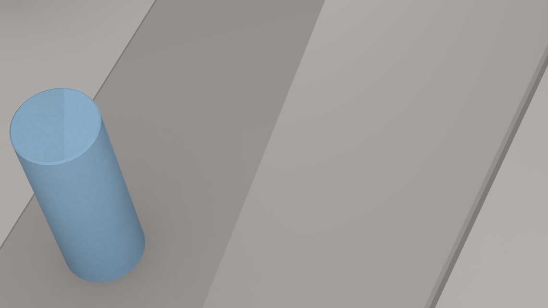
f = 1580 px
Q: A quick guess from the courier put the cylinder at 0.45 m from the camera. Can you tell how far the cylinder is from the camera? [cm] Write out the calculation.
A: Actual size ≈ 2.1 cm
Edge pixels: (37, 200), (121, 170)
Size in the image = √((121 - 37)² + (200 - 170)²) = 89 px
Distance from the camera = focal length × actual size / size in the image = 1580 × 2.1 / 89 = 37.3 cm
